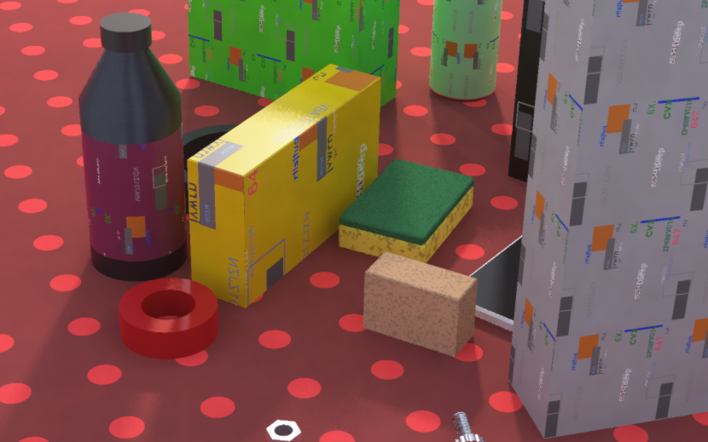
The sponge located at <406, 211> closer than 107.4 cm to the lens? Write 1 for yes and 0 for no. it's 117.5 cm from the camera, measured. 0
